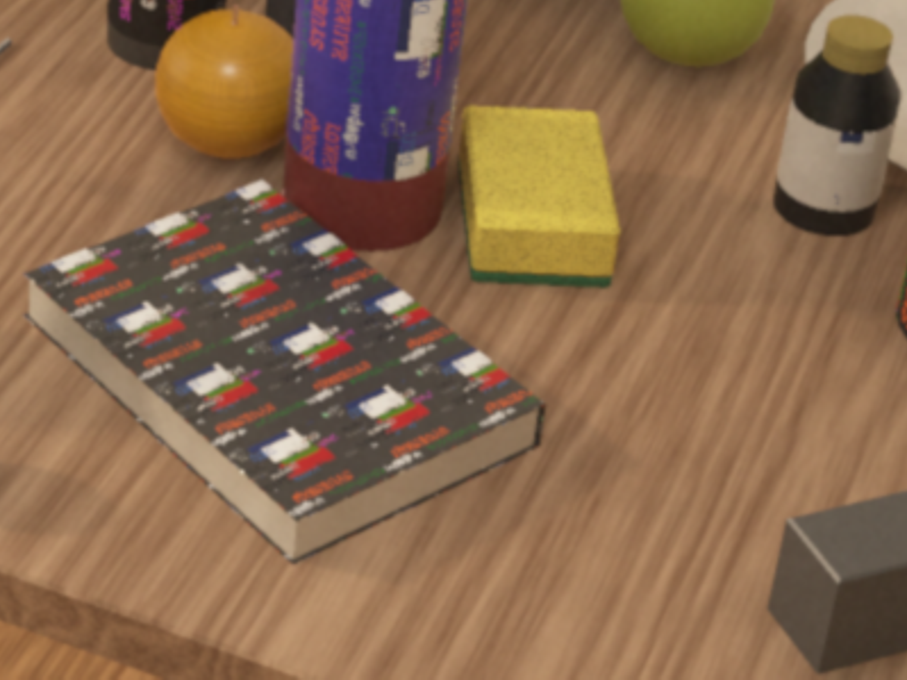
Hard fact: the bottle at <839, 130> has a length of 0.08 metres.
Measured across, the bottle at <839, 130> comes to 0.04 metres.
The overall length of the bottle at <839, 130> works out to 0.08 metres.
